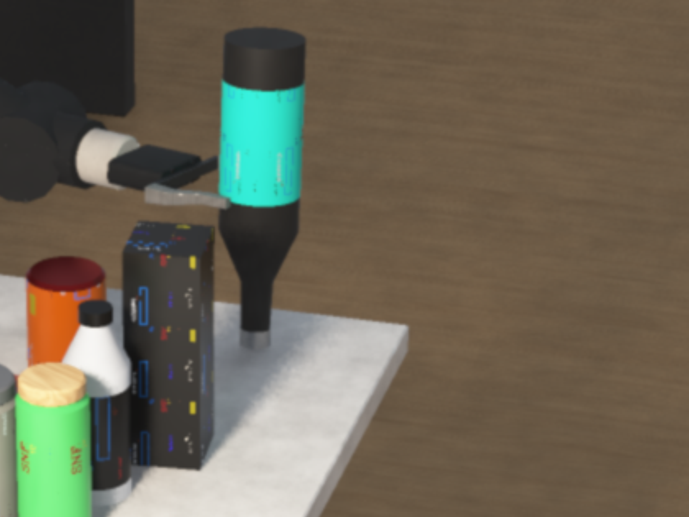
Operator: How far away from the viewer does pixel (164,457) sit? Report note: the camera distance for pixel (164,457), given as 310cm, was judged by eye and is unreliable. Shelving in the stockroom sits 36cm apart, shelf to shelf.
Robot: 286cm
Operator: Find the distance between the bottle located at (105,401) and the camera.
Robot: 276cm
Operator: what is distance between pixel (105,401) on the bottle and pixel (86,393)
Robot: 6cm
